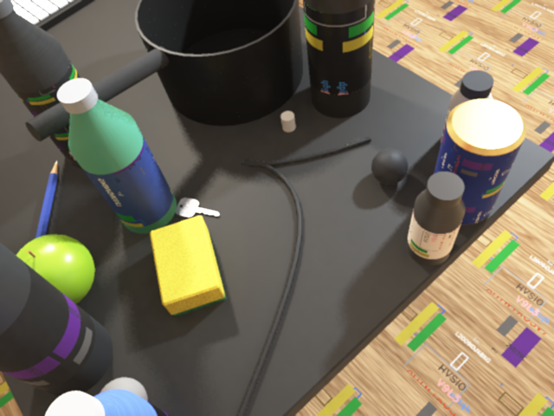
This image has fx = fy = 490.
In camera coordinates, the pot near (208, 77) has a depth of 55.8 centimeters.
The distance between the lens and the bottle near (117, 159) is 44.9 centimeters.
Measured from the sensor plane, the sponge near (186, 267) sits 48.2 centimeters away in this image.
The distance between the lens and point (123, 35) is 76.1 centimeters.
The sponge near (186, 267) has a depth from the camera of 48.2 centimeters.
